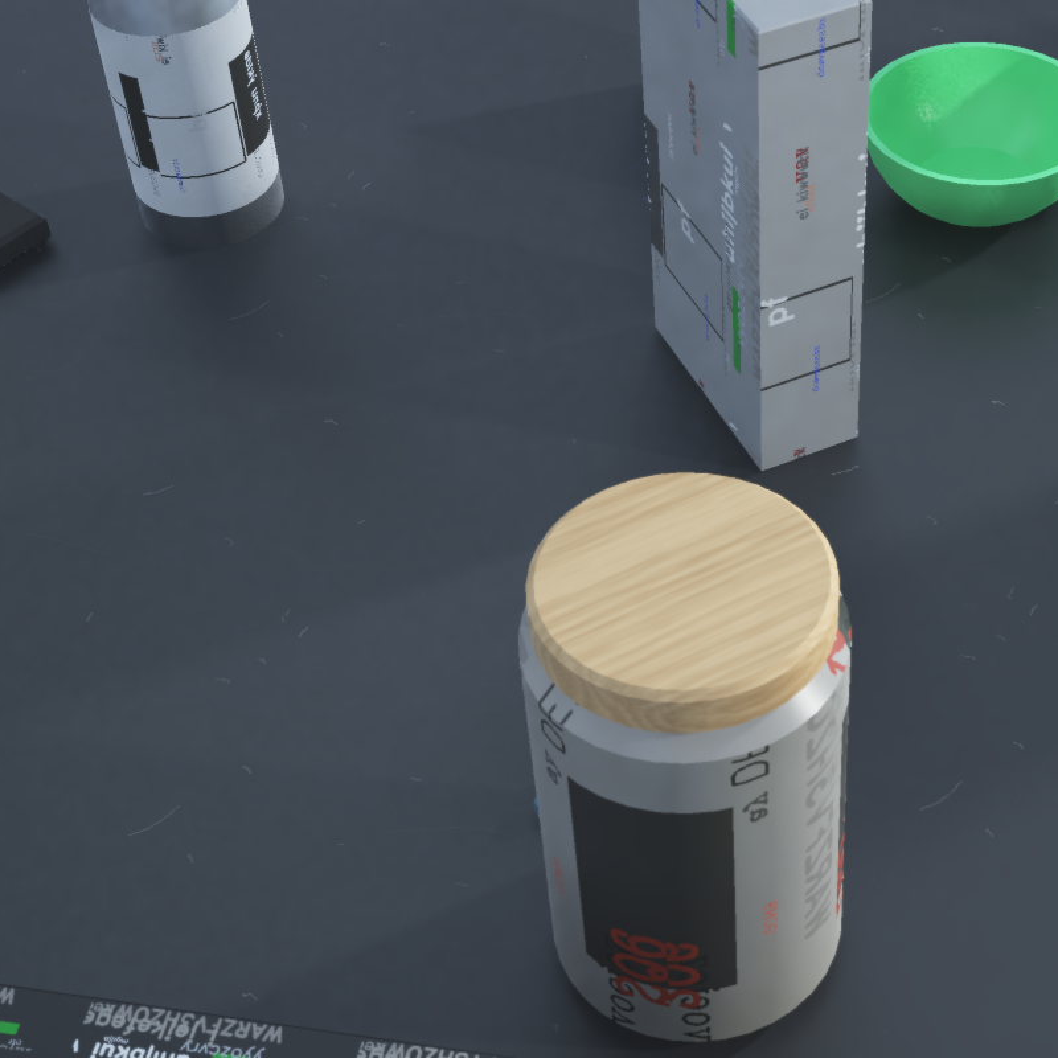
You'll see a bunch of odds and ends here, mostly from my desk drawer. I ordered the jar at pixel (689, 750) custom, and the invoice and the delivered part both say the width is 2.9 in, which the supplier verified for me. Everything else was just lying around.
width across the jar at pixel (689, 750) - 2.9 in
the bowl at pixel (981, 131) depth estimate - 33.5 in
